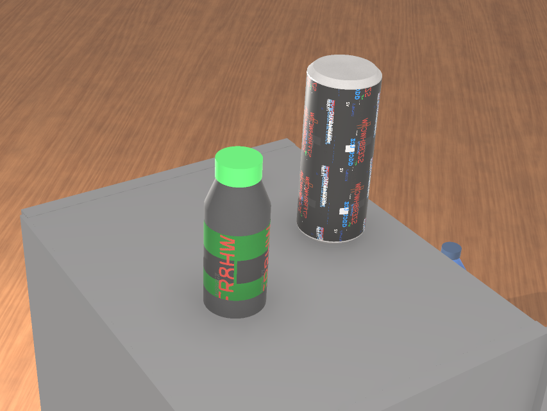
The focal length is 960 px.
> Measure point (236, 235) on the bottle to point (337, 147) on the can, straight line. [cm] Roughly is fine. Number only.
11
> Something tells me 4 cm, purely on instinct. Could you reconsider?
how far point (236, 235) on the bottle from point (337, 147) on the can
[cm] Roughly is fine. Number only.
11
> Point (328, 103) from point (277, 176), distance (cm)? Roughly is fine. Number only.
16
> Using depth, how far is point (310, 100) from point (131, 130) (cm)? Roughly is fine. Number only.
144
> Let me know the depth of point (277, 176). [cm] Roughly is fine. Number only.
81
